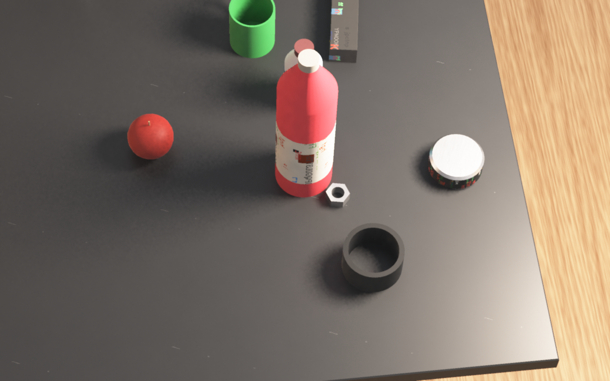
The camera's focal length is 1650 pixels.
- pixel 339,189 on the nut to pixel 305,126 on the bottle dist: 0.2 m.
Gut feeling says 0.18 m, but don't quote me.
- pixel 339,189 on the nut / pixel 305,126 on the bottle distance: 0.2 m.
